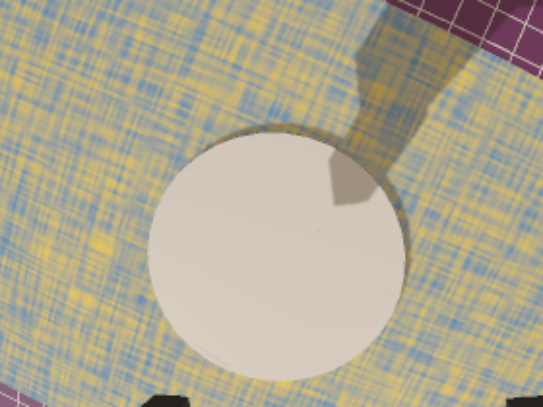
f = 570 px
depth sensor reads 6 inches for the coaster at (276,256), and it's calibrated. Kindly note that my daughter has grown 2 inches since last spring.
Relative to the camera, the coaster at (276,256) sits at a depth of 6 inches.
